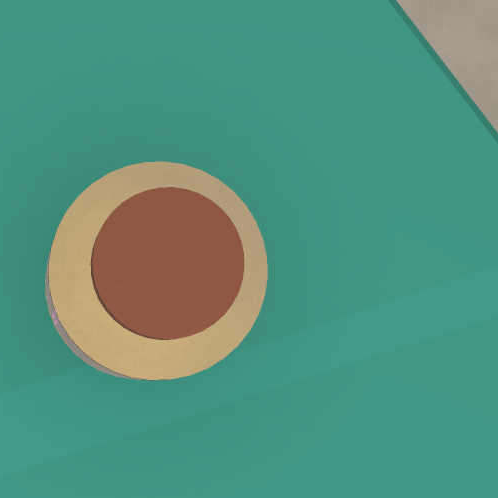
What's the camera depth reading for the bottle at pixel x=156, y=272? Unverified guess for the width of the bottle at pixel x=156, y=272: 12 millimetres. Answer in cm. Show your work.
Physical size ≈ 4.6 cm
Edge pixels: (49, 256), (265, 286)
Size in the image = √((265 - 49)² + (286 - 256)²) = 218 px
Focal length ≈ 2500 px
Depth = focal length × physical size / size in the image = 2500 × 4.6 / 218 = 52.8 cm
